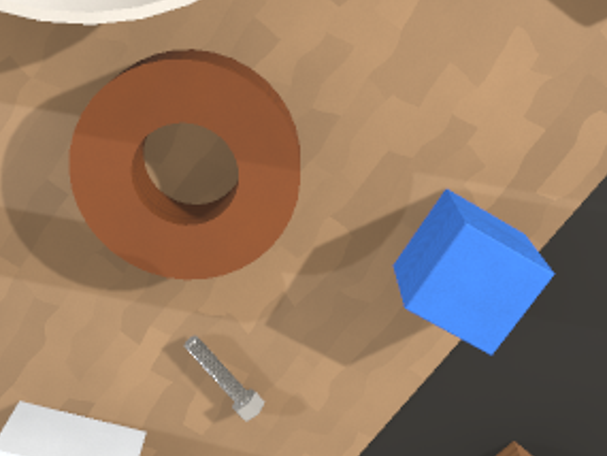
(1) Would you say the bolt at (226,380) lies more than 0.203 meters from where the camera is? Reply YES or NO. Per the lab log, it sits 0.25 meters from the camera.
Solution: YES
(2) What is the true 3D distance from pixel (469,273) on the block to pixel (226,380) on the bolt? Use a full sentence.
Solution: In the real scene, pixel (469,273) on the block and pixel (226,380) on the bolt are separated by 0.09 meters, point to point.
